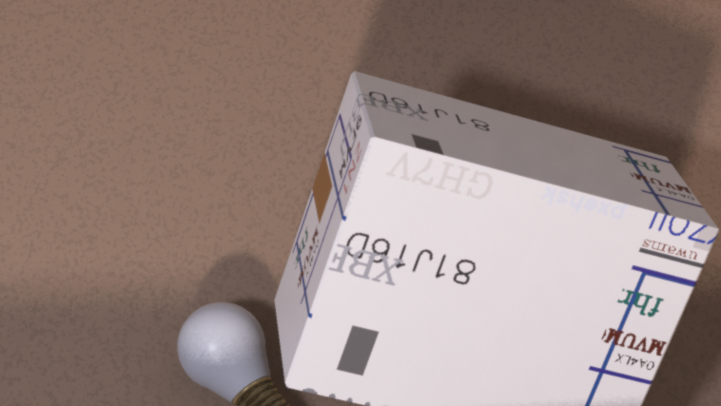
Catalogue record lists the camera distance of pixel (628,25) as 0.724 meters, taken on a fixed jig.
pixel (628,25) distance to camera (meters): 0.724
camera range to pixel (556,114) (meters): 0.707
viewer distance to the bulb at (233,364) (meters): 0.629
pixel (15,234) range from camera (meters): 0.678
